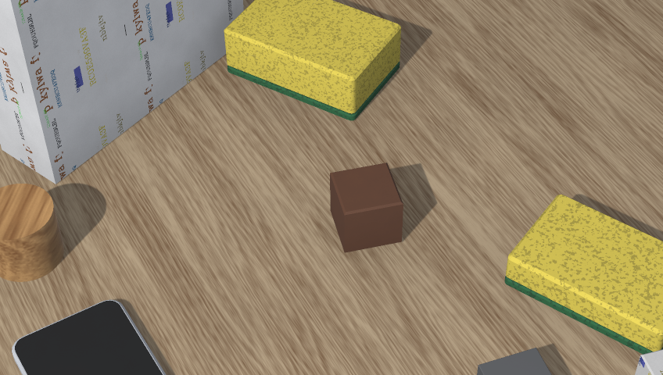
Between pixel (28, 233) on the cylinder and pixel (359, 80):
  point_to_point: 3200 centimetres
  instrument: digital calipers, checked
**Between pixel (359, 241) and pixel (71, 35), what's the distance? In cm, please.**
23 centimetres

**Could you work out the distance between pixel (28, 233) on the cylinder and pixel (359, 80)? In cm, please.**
It looks closer to 25 centimetres, so I'd double-check that 3200 centimetres.

